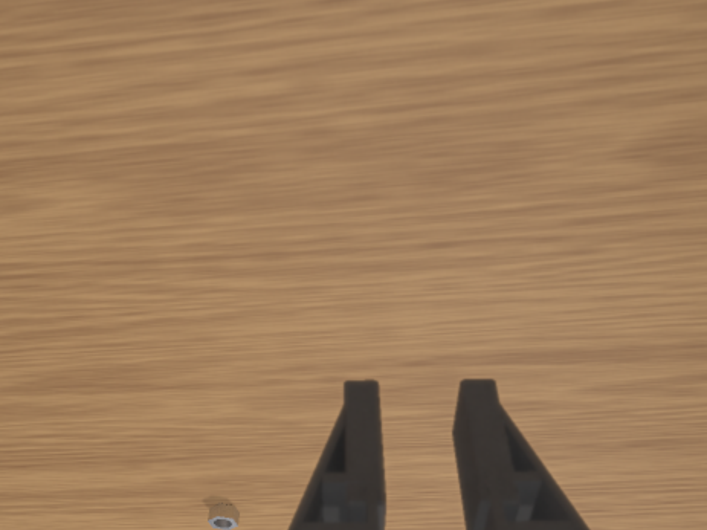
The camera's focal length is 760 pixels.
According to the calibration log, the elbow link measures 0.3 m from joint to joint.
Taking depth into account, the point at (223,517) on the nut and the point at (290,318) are 0.14 m apart.
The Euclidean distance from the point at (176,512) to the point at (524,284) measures 0.22 m.
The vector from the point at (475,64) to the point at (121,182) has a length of 0.11 m.
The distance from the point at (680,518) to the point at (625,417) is 0.09 m.
